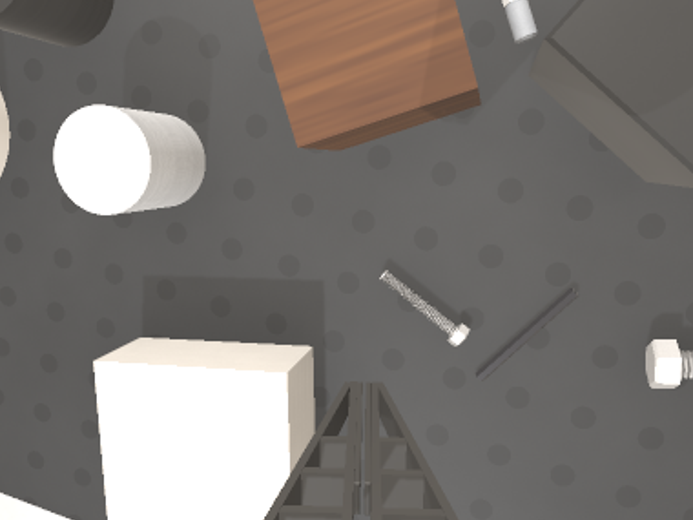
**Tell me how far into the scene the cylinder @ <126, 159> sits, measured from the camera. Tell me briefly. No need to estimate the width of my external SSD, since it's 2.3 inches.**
Around 8.5 inches.

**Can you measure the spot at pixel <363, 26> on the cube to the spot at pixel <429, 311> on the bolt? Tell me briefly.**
My estimate is 4.2 inches.

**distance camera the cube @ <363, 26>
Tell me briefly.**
Looks like 7.1 inches.

